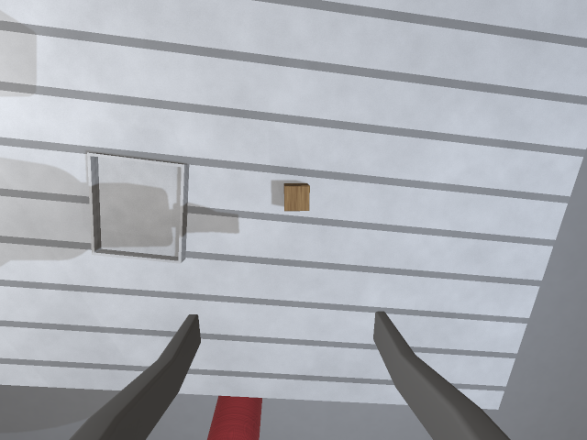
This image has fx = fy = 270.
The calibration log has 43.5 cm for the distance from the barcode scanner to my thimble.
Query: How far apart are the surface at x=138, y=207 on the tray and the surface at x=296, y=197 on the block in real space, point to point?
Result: Approx. 15.4 cm.
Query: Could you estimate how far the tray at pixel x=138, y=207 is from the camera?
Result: Approx. 26.4 cm.
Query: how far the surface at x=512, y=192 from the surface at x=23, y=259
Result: Approx. 49.9 cm.
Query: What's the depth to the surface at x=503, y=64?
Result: Approx. 25.1 cm.
